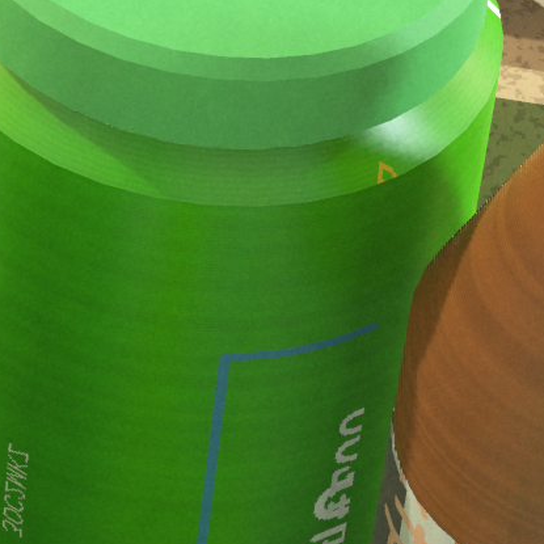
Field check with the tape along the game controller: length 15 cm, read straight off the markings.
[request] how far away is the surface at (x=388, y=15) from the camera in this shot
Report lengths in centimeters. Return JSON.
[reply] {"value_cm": 56.5}
